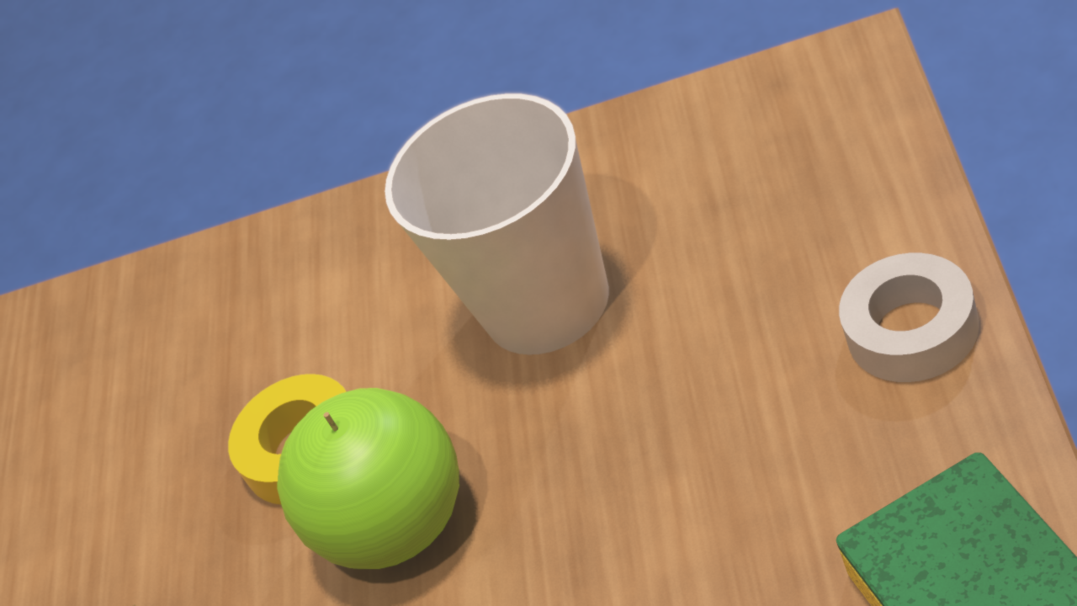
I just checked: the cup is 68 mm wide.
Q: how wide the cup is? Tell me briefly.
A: 68 mm wide.
